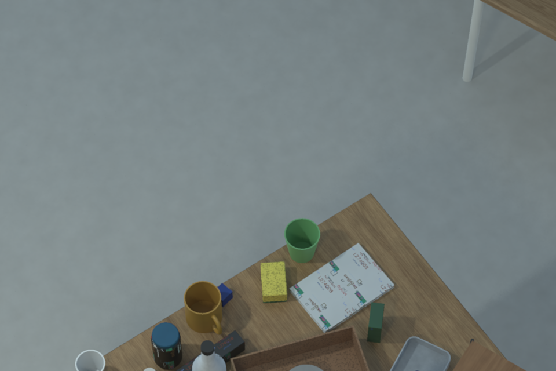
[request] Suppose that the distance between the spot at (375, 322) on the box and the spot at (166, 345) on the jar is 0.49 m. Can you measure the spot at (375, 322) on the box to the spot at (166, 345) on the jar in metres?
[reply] I get 0.49 m.
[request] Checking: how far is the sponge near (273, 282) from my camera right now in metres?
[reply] The camera is 4.51 m from the sponge near (273, 282).
